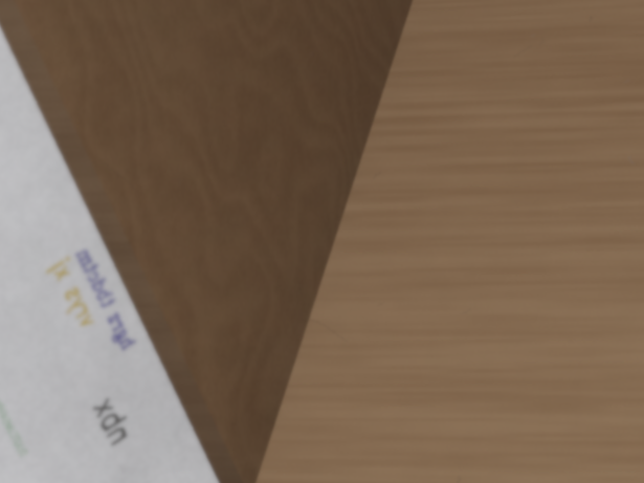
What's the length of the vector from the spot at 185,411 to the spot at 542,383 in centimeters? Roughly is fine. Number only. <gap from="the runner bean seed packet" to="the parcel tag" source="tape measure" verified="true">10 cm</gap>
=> 6
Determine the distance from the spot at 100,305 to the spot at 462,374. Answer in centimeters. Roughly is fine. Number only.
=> 19
